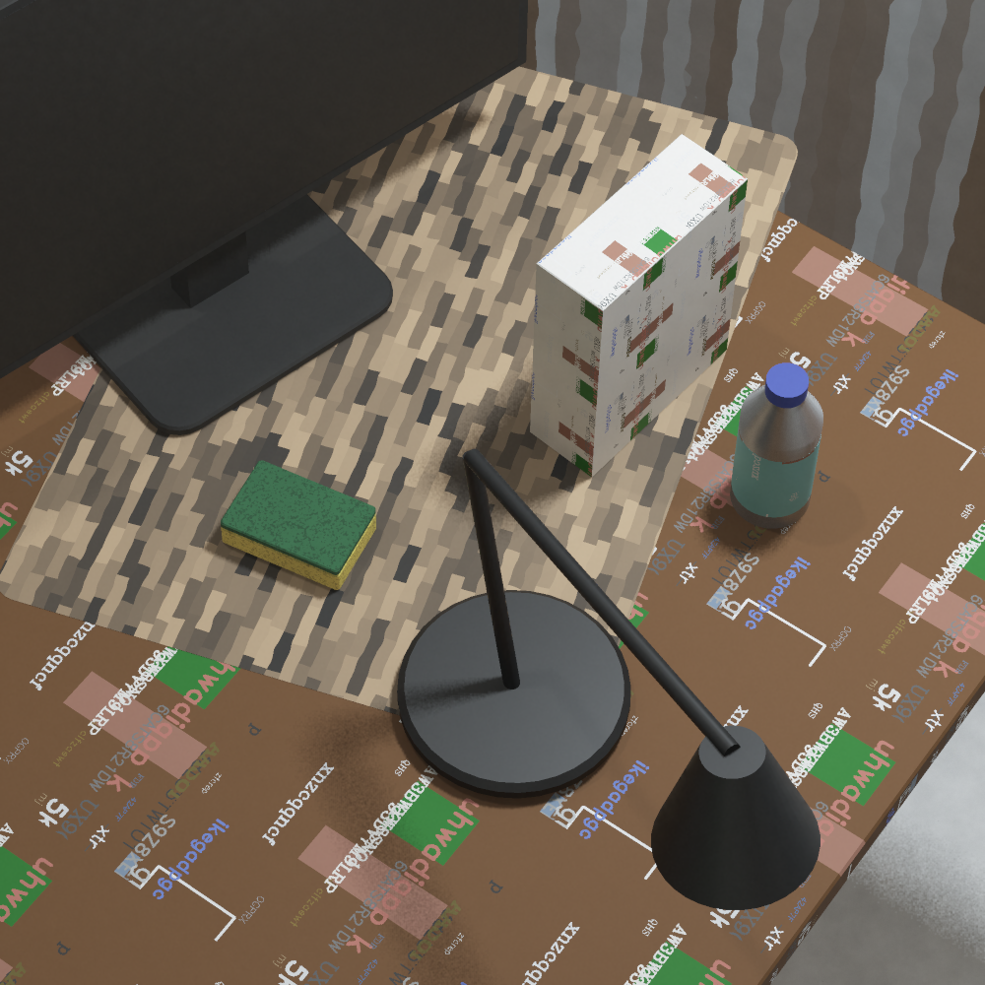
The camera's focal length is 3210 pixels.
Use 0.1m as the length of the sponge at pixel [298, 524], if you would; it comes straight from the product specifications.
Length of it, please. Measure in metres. 0.1m
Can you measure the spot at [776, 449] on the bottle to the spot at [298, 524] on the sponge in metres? 0.3m
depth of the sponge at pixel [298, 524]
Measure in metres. 2.3m
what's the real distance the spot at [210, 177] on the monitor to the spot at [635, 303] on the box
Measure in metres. 0.3m
